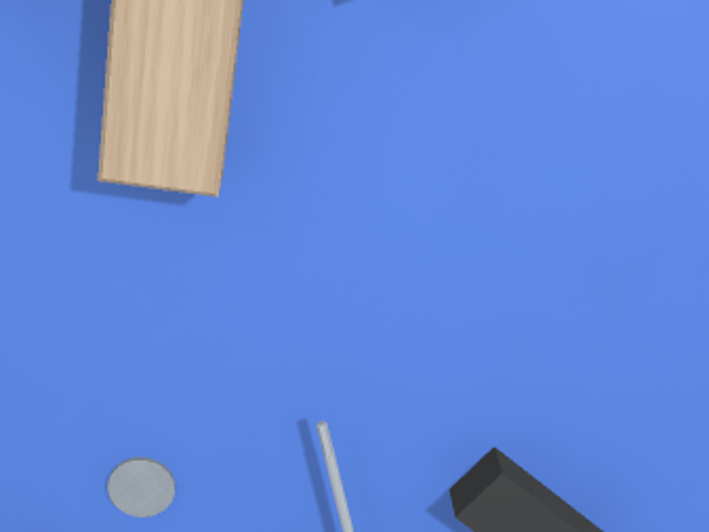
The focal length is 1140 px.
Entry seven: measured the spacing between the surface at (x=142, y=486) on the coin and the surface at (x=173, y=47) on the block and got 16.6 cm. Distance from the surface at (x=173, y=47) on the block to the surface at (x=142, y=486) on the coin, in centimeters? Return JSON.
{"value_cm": 16.6}
